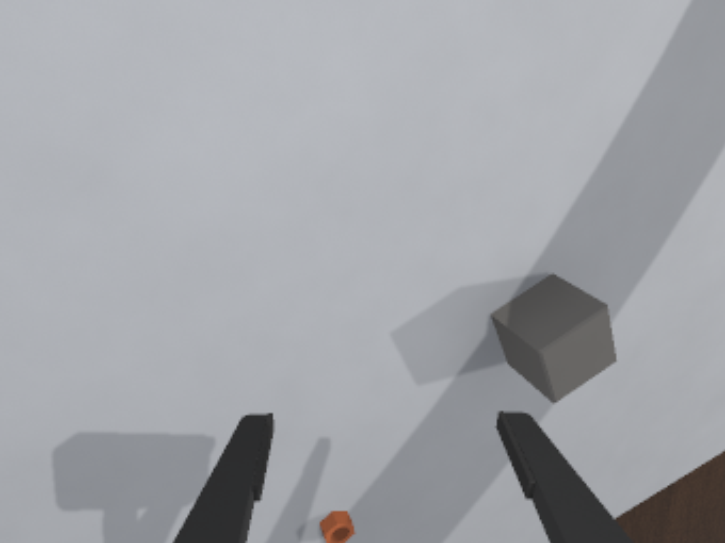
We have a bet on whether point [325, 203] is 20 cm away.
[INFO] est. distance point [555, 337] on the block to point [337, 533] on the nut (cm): 18.7
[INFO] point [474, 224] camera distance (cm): 27.6
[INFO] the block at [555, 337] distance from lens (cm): 27.3
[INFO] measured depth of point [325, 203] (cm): 23.8
